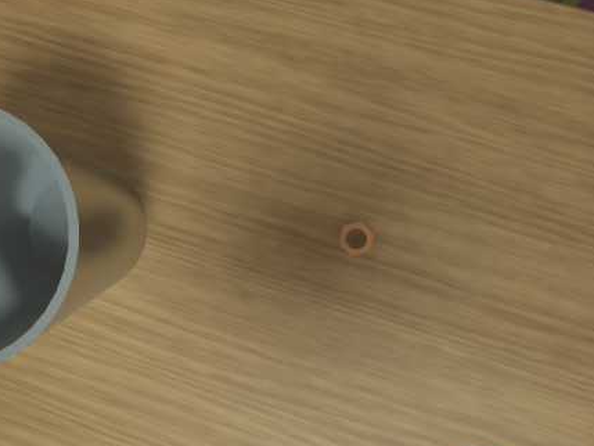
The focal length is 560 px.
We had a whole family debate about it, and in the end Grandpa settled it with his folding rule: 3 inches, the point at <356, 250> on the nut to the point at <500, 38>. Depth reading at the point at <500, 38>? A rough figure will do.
about 6 inches
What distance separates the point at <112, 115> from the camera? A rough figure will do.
about 7 inches
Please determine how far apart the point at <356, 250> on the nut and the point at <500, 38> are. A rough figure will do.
3 inches
